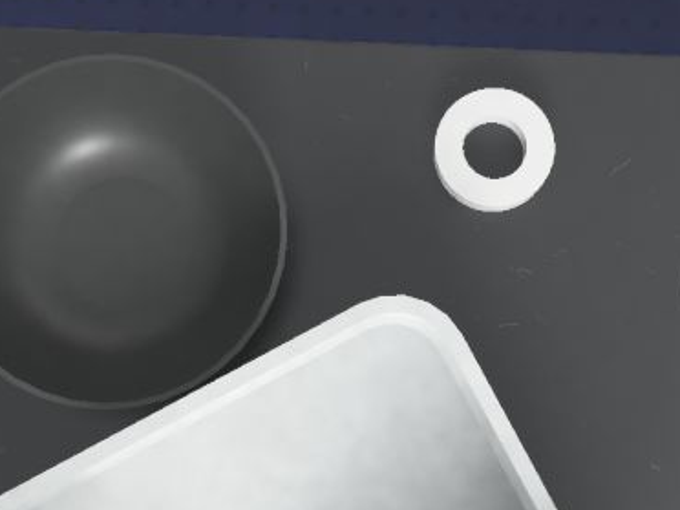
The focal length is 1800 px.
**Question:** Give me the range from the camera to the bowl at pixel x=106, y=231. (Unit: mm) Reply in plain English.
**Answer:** Maybe 912 mm.

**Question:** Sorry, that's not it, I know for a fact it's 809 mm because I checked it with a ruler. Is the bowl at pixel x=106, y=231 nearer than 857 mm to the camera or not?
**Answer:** Yes.

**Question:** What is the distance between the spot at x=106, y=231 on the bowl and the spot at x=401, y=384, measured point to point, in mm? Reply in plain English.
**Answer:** I get 148 mm.

